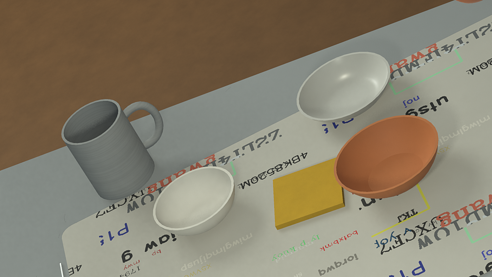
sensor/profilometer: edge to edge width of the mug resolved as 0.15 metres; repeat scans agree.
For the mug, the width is 0.15 metres.
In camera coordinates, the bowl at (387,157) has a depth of 2.65 metres.
